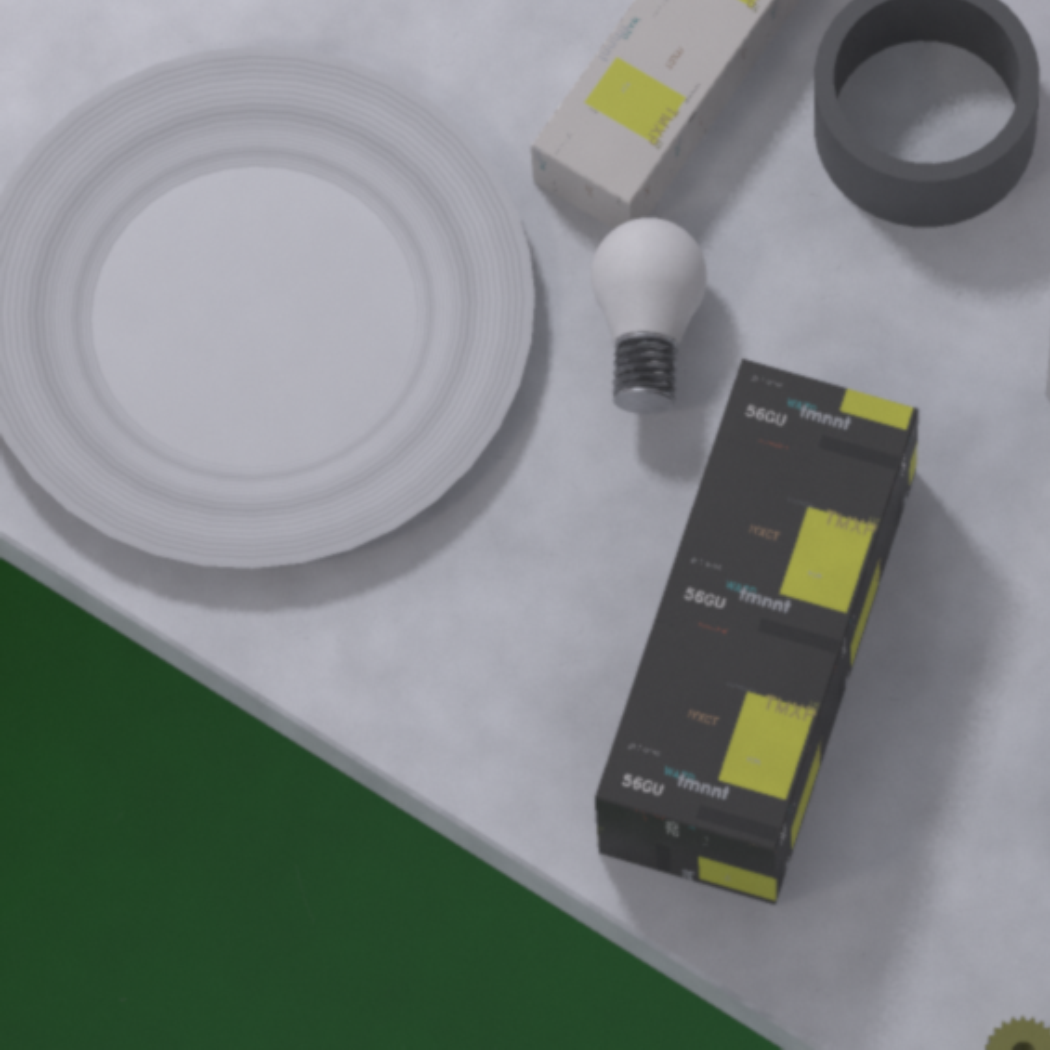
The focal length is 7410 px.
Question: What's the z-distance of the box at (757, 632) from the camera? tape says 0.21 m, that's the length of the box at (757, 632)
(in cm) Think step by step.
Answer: Physical size = 21.0 cm (as stated)
Edges: (676, 876), (836, 385)
Size in the image = √((836 - 676)² + (876 - 385)²) = 516 px
Distance from the camera = focal length · physical size / size in the image = 7410 · 21.0 / 516 = 301.6 cm
